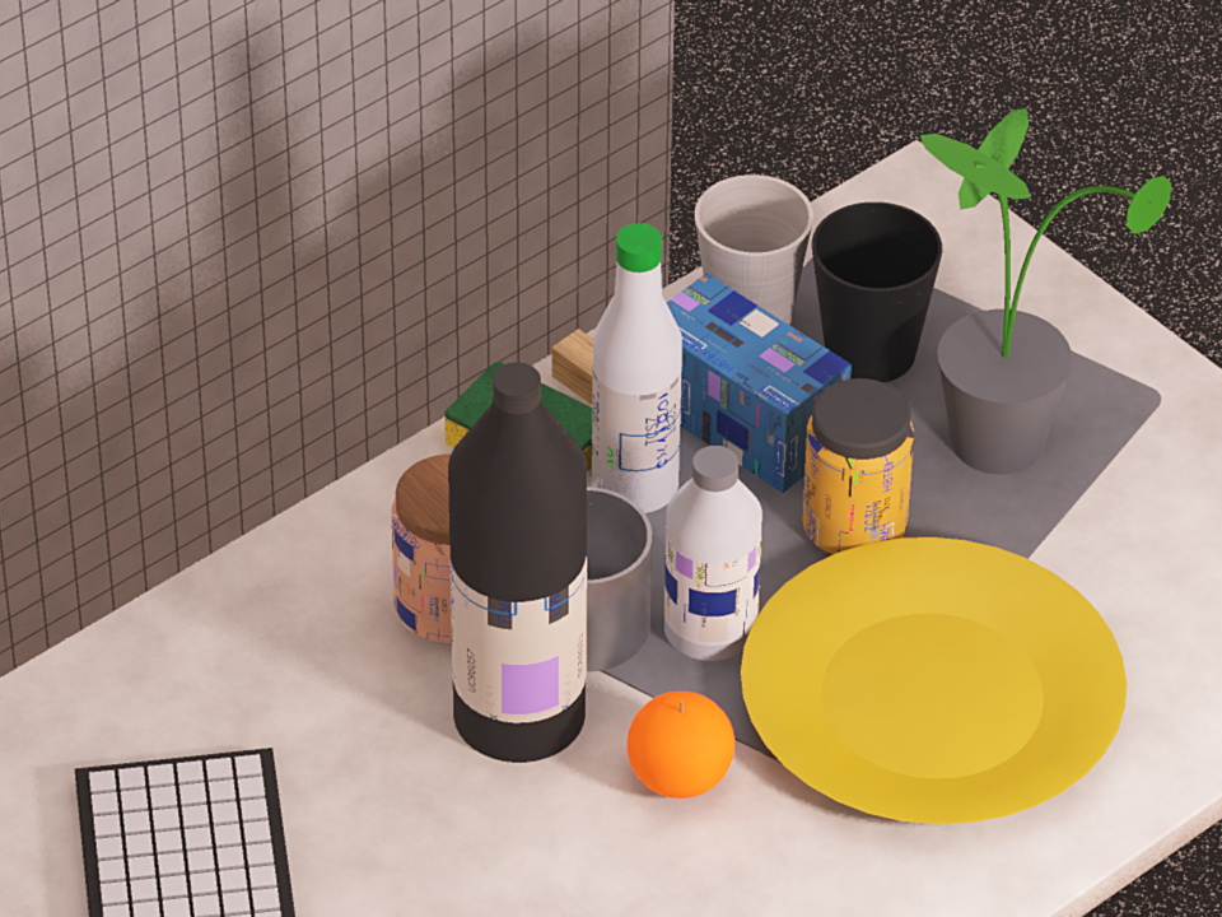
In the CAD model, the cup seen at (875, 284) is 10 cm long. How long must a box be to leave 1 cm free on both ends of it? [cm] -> 12
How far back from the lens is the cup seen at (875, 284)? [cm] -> 314
